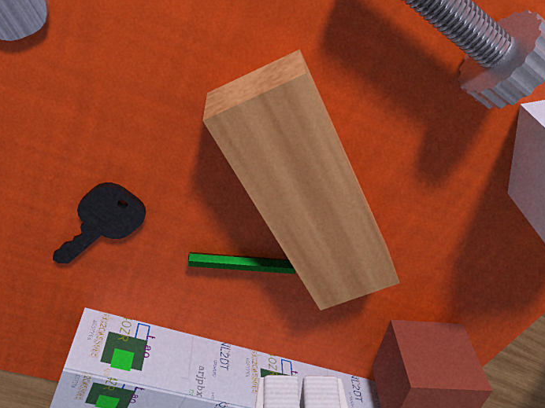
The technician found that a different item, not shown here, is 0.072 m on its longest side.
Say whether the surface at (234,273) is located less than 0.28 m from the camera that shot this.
Yes.
